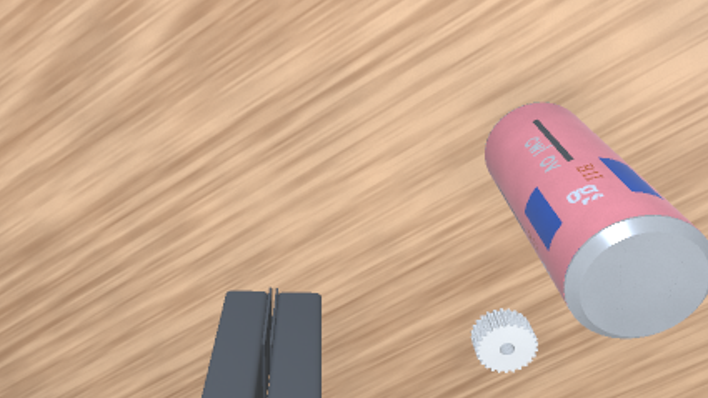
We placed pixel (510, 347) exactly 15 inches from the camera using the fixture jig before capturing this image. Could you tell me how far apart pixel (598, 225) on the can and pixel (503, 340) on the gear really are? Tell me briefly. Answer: I get 6.4 inches.
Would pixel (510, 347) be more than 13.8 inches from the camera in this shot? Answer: Yes
